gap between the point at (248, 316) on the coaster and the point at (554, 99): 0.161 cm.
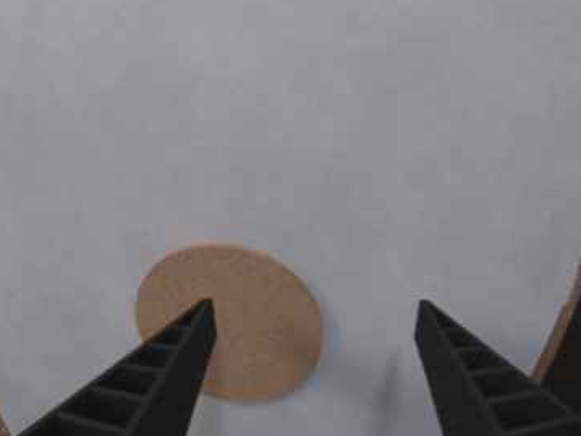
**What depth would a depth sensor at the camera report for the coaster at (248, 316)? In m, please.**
Approx. 0.161 m

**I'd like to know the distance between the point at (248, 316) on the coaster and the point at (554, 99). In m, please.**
I think there's been a mix-up: it looks like 0.161 m, not 0.161 cm.

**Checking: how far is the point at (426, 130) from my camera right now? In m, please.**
Approx. 0.134 m

